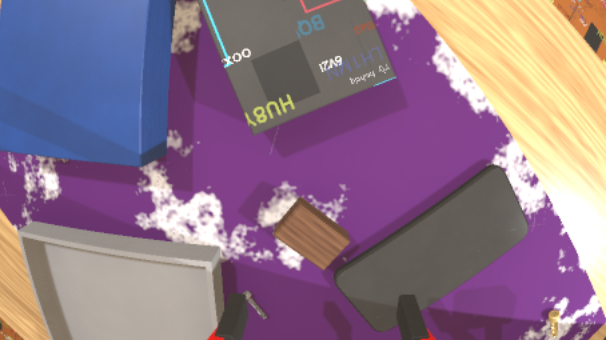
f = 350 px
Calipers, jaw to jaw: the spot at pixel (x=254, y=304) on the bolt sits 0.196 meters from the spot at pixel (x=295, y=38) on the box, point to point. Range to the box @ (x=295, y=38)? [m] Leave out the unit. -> 0.189
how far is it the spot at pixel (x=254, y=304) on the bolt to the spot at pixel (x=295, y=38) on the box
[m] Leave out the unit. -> 0.196
